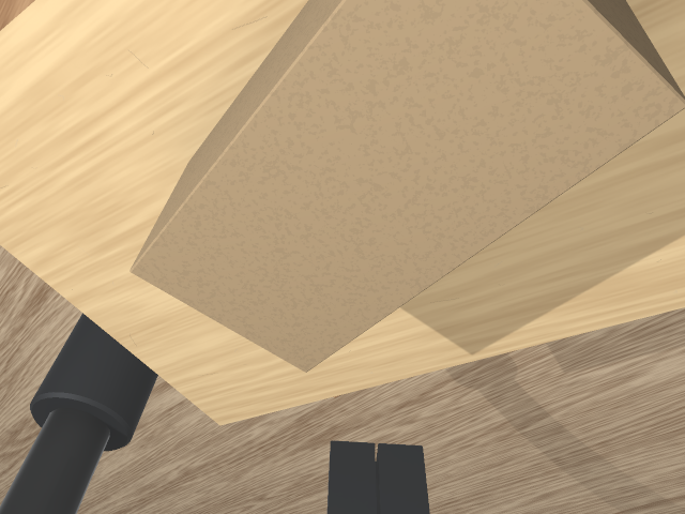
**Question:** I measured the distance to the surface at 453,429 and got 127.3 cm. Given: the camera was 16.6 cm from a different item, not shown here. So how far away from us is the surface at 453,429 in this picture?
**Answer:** 127.3 cm

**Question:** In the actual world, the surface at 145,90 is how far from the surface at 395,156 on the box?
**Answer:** 13 cm

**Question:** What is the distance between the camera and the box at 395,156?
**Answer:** 16.7 cm

